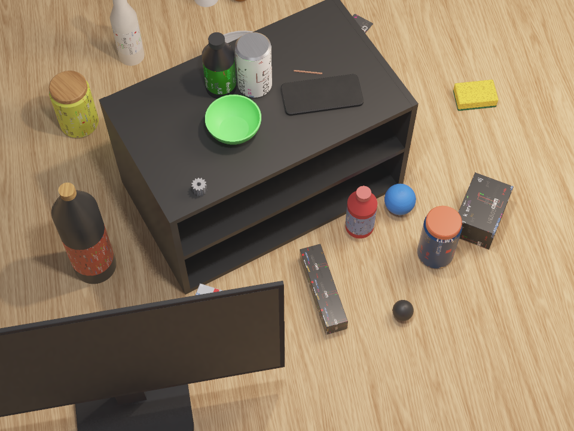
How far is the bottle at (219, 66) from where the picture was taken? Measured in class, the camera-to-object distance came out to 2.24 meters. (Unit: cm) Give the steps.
Depth: about 224.0 cm (from the question)
Answer: 224.0 cm
